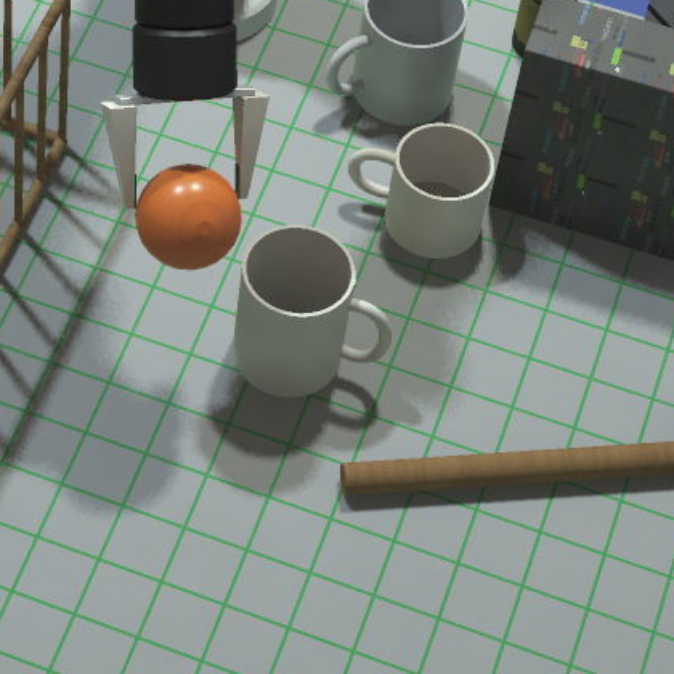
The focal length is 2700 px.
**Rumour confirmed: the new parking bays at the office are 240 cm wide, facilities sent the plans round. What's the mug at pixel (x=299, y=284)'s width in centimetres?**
11 cm

